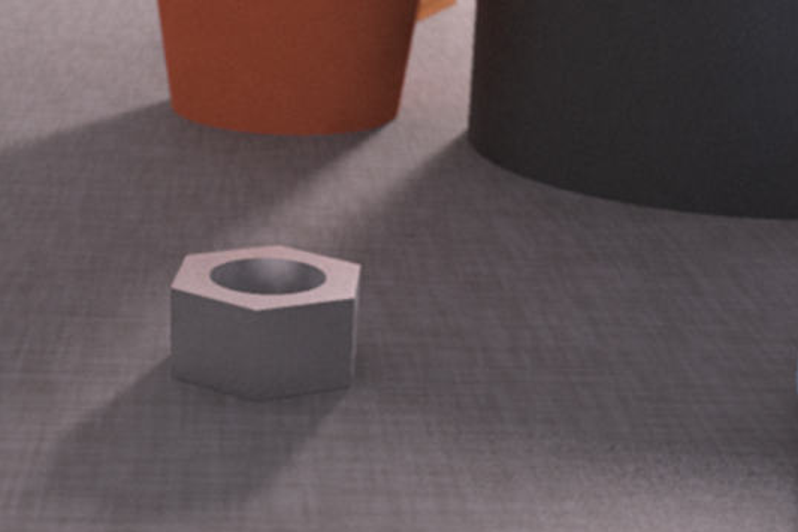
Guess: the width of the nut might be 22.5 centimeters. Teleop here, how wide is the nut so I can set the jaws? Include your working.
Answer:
Distance ≈ 23.6 cm
Opposite edges: (171, 323), (356, 323)
Size in the image = 356 - 171 = 185 px
Focal length ≈ 1690 px
True size = distance × size in the image / focal length = 23.6 × 185 / 1690 = 2.6 cm
